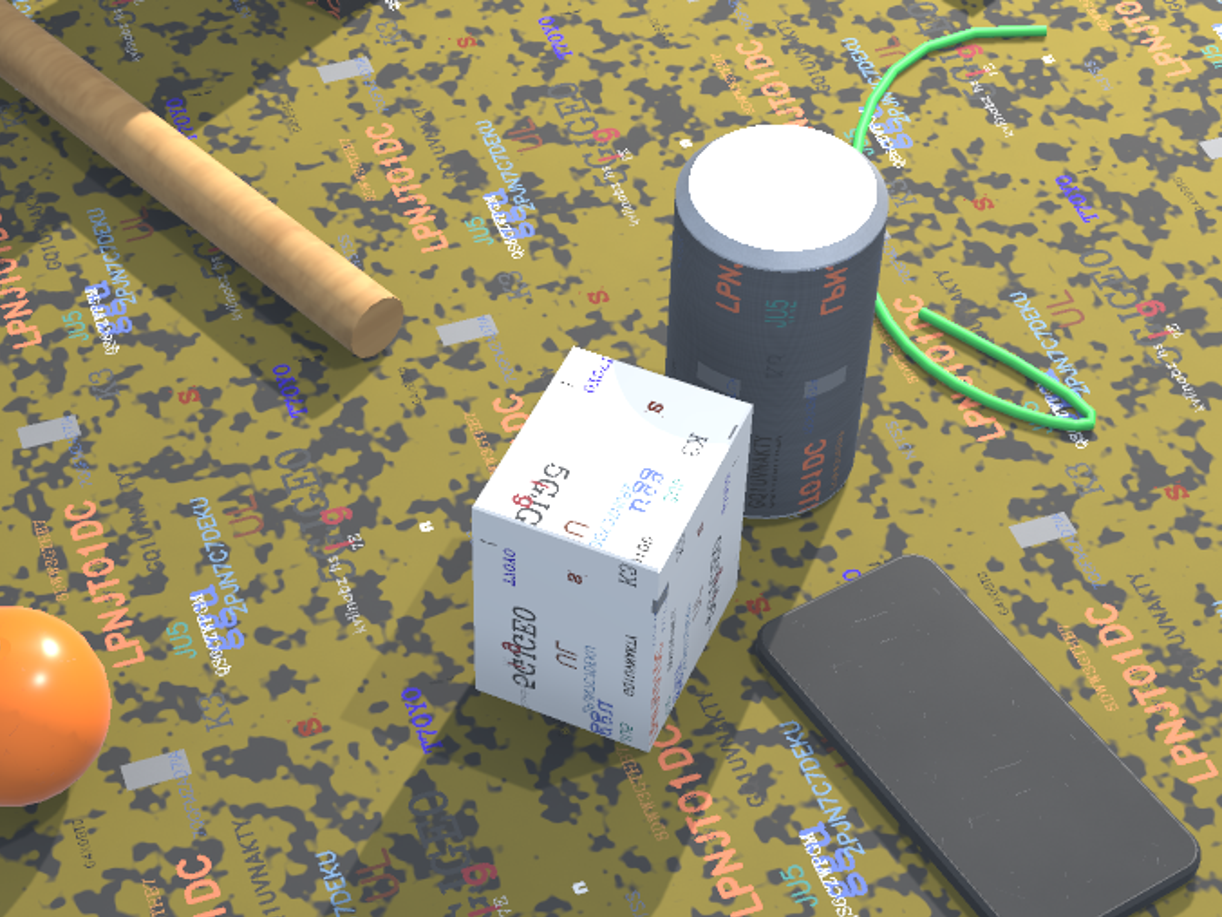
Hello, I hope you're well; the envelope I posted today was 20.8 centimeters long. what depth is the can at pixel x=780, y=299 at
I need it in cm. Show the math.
Actual size: about 6.4 cm
Endpoints: (669, 315), (871, 327)
Size in the image = sqrt((871 - 669)^2 + (327 - 315)^2) = 202 px
Focal length: about 2750 px
Distance = focal length * actual size / size in the image = 2750 * 6.4 / 202 = 87.1 cm
